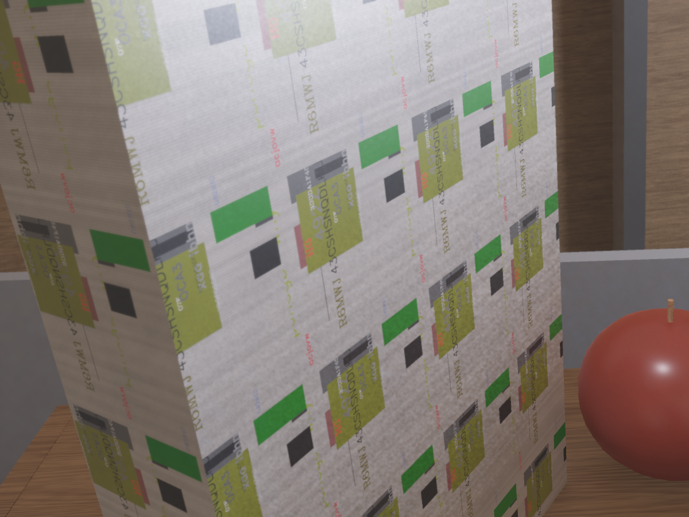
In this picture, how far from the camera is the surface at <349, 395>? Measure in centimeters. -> 22.9 cm
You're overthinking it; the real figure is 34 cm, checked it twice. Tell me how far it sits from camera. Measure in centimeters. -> 34 cm
